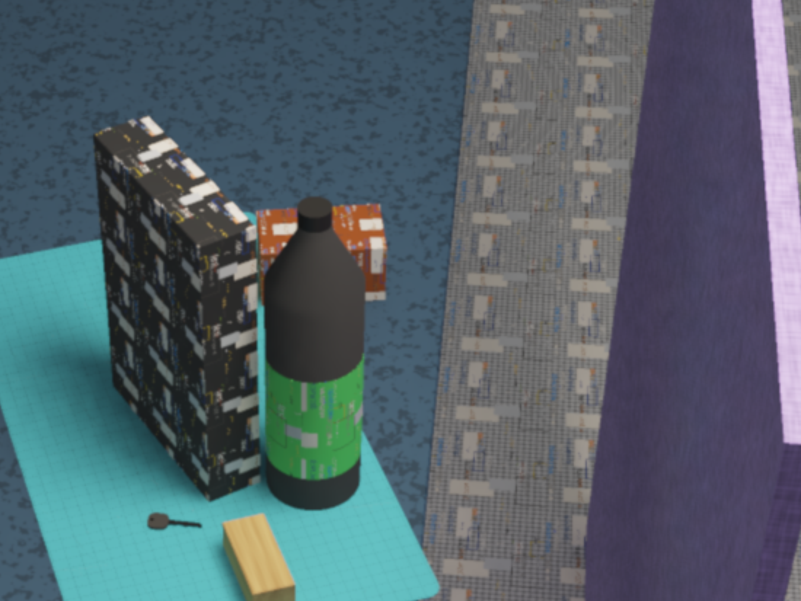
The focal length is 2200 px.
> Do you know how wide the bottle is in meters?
0.09
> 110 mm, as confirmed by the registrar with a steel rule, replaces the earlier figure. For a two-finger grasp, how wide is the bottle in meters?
0.11
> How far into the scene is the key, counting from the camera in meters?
2.57
